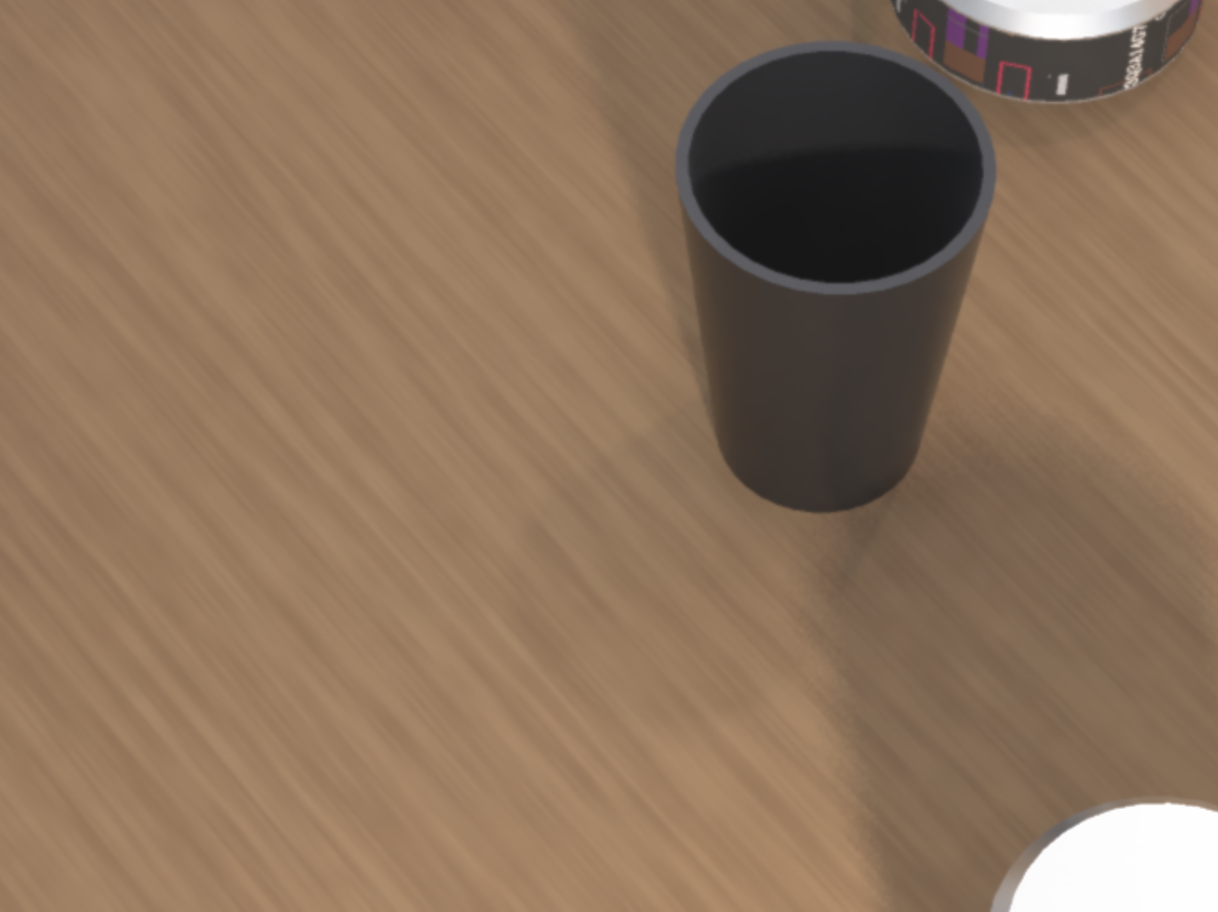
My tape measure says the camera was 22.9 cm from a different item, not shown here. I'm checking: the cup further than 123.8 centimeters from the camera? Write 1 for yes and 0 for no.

0

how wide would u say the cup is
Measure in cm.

6.7

